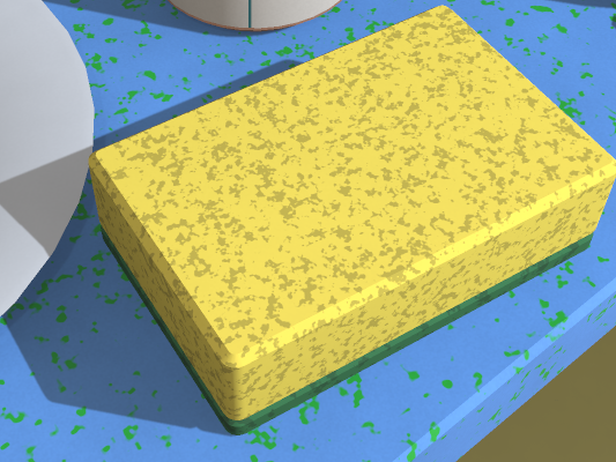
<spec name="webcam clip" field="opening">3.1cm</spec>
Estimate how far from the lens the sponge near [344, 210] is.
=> approx. 24.2cm
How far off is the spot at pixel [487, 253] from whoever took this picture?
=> approx. 24.5cm
